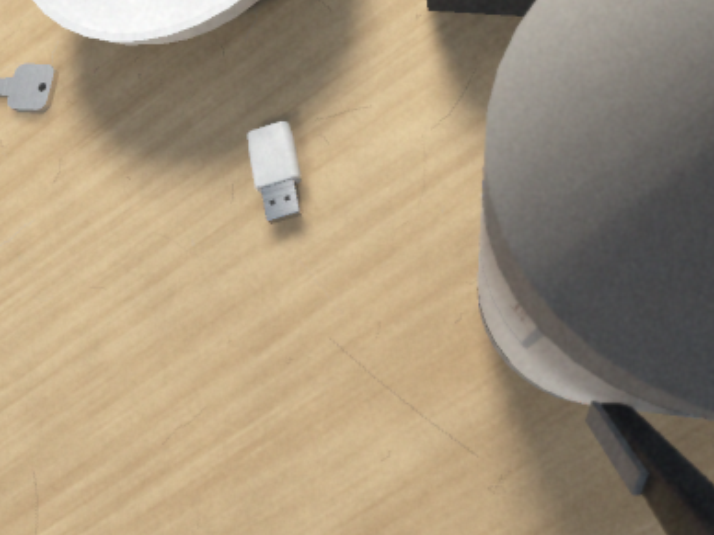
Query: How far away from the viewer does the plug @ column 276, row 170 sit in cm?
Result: 19 centimeters
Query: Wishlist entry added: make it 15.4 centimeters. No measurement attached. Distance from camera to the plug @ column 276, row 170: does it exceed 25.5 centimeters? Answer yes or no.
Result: no
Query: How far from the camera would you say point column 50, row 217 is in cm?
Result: 21.3 centimeters
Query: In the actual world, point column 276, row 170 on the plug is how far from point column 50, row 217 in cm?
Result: 9.6 centimeters
